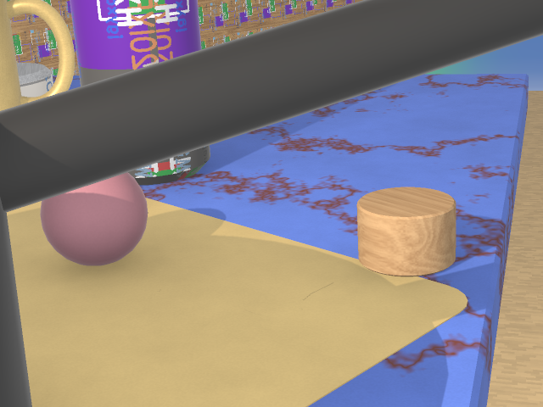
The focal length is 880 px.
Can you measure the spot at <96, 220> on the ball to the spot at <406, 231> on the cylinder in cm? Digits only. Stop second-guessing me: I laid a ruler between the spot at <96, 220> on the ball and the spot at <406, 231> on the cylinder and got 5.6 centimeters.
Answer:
5.6
